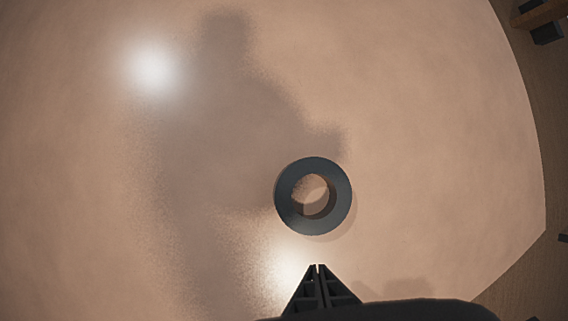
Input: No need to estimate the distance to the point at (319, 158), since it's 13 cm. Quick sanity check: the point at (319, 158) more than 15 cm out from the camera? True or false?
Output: false
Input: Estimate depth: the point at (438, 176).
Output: 15.4 cm
